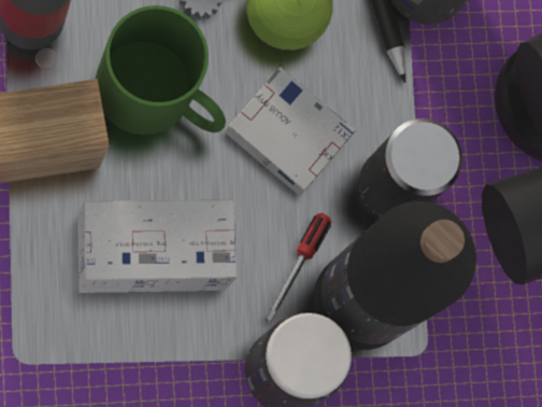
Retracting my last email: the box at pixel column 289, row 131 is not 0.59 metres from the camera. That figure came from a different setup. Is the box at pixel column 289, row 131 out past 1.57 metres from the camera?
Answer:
Yes
